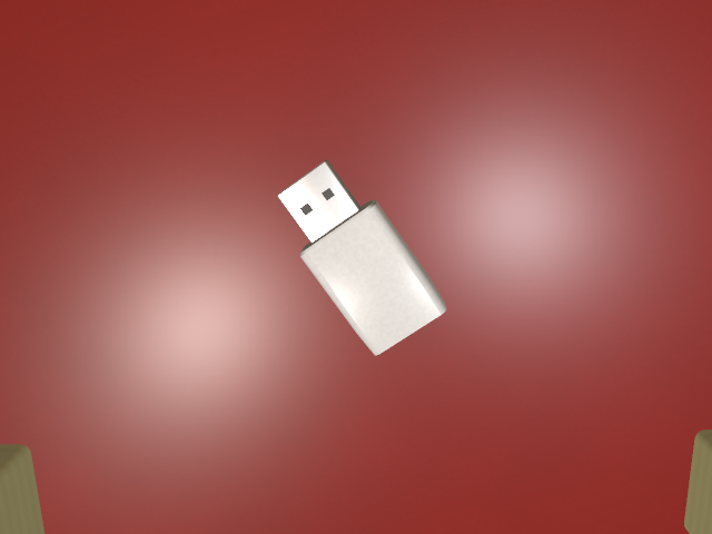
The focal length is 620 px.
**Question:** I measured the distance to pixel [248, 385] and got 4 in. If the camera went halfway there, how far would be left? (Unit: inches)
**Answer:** 2 in.

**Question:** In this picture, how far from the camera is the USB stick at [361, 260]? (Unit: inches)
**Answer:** 3.5 in.

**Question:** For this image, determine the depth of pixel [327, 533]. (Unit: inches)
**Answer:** 4.2 in.

